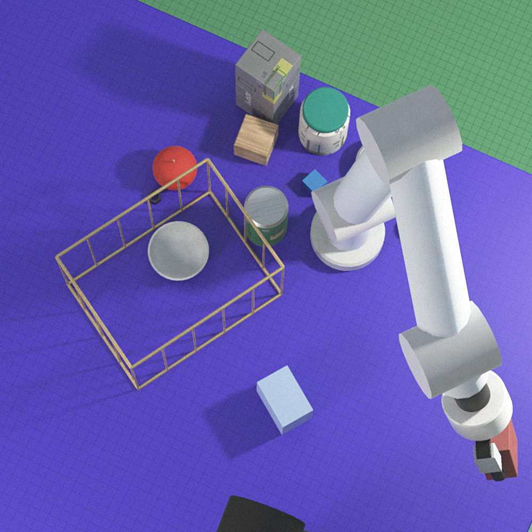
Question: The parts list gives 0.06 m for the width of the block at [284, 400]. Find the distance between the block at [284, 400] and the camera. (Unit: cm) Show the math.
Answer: True span = 6.0 cm (from the question)
Opposite edges: (267, 409), (301, 390)
Span in pixels = √((301 − 267)² + (409 − 390)²) = 39 px
Focal length ≈ 1880 px
Distance = focal length × true span / span in pixels = 1880 × 6.0 / 39 = 289.2 cm
